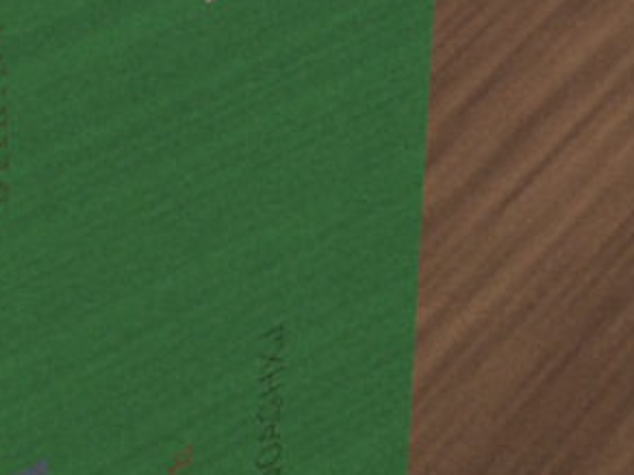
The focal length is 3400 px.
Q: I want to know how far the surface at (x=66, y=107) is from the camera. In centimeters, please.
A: About 32.4 cm.
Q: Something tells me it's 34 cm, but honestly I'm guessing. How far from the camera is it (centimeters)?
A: About 32.4 cm.
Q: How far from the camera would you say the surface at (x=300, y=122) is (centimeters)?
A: About 35.1 cm.
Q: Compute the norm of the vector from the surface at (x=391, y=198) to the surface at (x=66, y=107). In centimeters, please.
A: About 5.6 cm.
